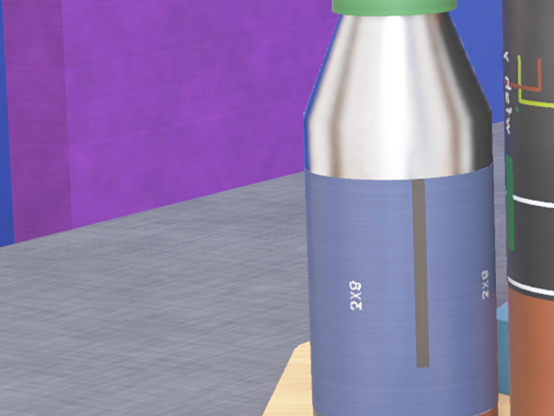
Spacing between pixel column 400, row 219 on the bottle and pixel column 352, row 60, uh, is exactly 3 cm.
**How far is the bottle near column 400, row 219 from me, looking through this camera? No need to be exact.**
53 cm

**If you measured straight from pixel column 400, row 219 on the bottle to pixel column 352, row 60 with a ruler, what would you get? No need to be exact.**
3 cm

